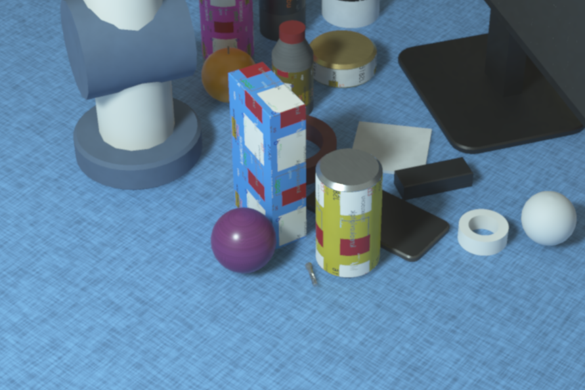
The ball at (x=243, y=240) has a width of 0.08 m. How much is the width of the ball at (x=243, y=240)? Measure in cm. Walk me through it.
Actual size = 8.0 cm, as given
No estimate is needed, so the answer is 8.0 cm.
